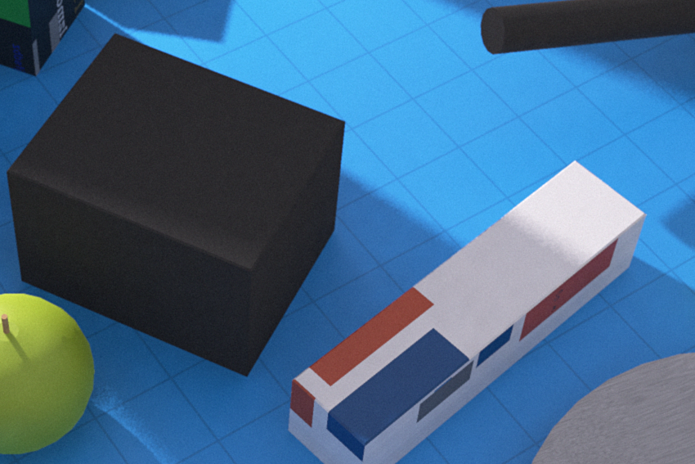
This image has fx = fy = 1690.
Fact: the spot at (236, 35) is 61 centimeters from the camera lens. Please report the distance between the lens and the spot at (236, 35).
61 centimeters

